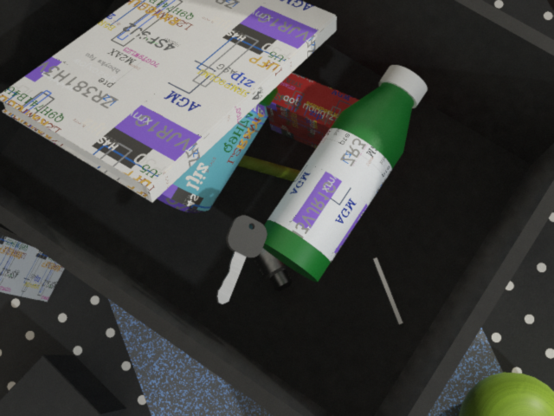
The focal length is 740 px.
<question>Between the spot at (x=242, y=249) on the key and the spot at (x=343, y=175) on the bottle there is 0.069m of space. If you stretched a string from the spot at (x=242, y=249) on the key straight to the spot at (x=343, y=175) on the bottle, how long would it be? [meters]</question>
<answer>It comes to 0.069m.</answer>
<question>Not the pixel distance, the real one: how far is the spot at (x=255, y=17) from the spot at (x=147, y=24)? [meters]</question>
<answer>0.062m</answer>
